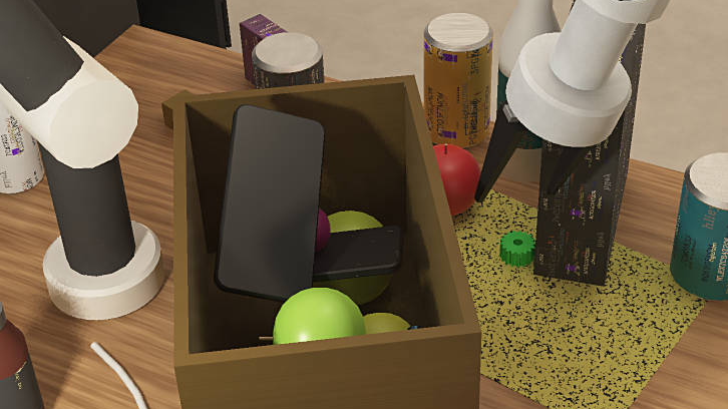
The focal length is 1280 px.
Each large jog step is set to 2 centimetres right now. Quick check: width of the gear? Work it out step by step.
Depth ≈ 113.2 cm
Endpoints: (499, 249), (534, 249)
Size in pixels = 534 − 499 = 35 px
Real size = depth × size in pixels ÷ focal length = 113.2 × 35 ÷ 1280 = 3.1 cm
